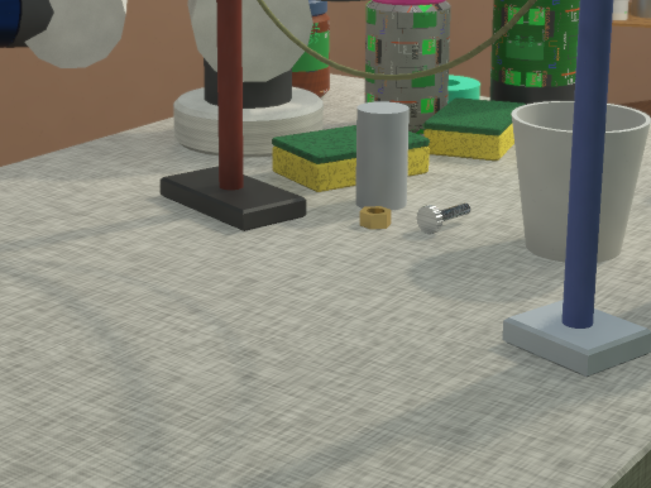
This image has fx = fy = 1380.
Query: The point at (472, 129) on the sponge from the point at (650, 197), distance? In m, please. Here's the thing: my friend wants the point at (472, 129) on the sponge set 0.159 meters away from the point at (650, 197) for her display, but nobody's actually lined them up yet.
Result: approximately 0.158 meters
